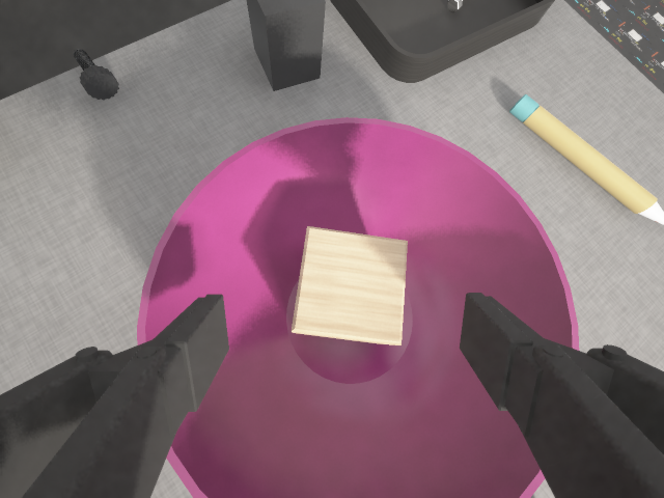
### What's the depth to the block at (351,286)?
Somewhere near 139 millimetres.

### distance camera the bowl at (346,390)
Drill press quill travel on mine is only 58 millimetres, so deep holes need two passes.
That's 172 millimetres.

